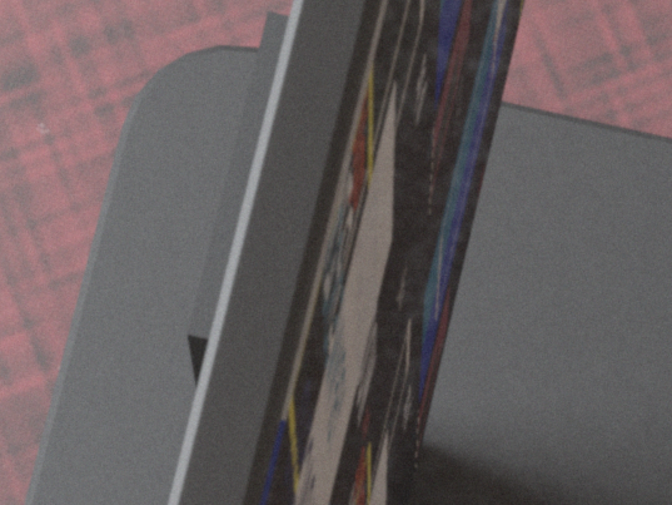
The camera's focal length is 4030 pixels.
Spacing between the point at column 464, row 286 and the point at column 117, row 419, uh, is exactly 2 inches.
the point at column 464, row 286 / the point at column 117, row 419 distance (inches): 2
